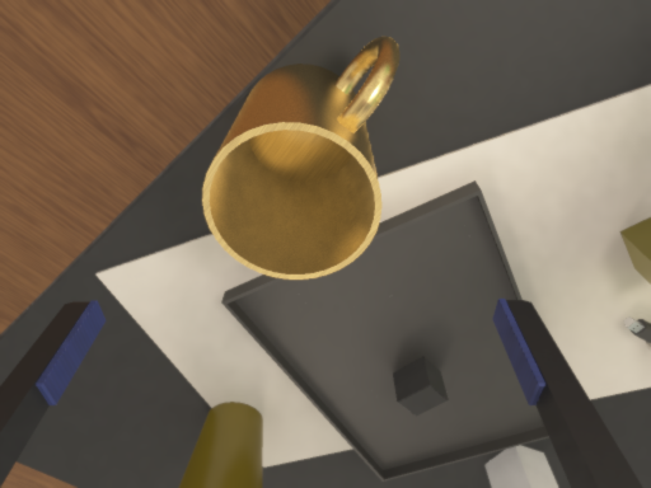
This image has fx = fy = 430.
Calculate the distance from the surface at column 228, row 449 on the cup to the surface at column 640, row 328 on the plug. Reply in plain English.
Straight line: 36.8 cm.

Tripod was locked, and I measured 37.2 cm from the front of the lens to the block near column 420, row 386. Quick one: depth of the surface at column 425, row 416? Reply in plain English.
It's 44.4 cm away.

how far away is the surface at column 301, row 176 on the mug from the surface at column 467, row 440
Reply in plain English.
Straight line: 35.8 cm.

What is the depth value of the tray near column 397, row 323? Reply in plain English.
The depth is 37 cm.

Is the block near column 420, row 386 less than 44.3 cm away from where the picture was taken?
yes

